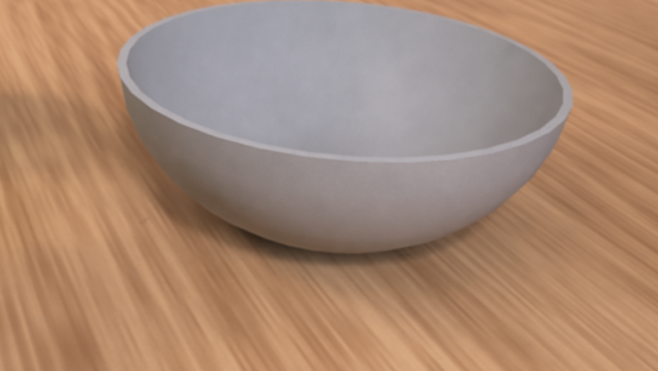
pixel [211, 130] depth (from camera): 24.8 centimetres
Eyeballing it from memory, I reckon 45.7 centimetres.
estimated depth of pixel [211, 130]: 24.8 centimetres
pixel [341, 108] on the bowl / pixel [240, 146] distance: 13.4 centimetres
